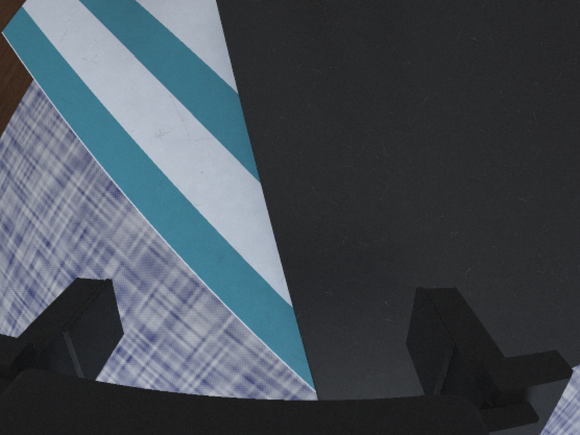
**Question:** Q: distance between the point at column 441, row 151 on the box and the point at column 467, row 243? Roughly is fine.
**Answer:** Approximately 4cm

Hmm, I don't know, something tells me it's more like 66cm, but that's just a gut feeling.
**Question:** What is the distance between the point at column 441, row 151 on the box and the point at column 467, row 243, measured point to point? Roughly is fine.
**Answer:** Approximately 4cm

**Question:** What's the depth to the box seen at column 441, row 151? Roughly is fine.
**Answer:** Approximately 15cm

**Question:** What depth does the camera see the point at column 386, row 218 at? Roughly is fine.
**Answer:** Approximately 15cm

